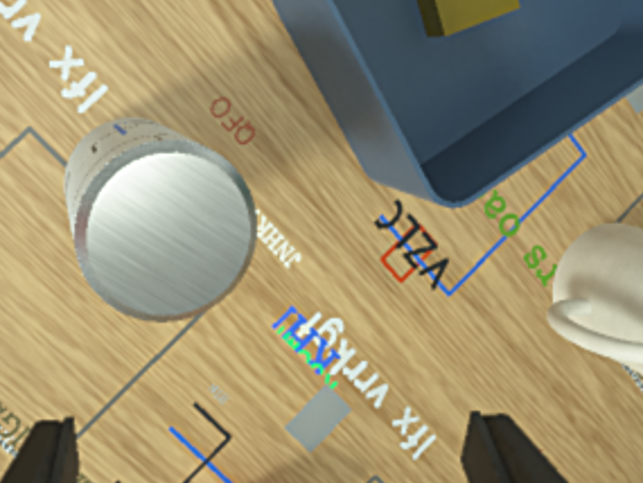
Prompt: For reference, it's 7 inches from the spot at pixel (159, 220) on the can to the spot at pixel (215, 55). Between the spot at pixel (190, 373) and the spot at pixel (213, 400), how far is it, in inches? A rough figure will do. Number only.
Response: 1

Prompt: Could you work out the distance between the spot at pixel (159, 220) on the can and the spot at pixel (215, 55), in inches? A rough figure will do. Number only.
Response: 7

